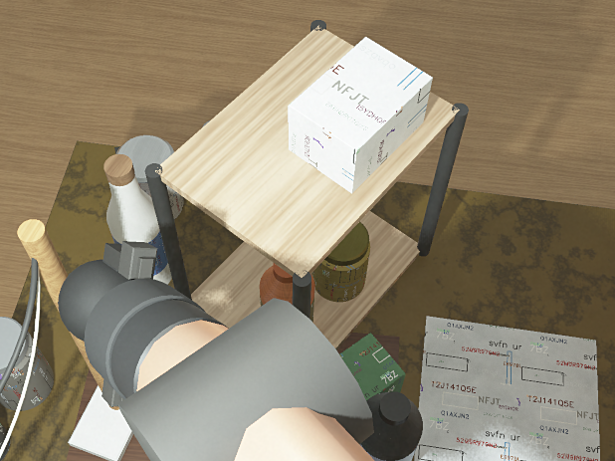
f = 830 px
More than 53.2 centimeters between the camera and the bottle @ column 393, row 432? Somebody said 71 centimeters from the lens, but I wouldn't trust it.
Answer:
Yes
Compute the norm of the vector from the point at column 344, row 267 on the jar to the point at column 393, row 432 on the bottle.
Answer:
21.8 centimeters
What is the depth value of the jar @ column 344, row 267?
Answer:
96.3 centimeters
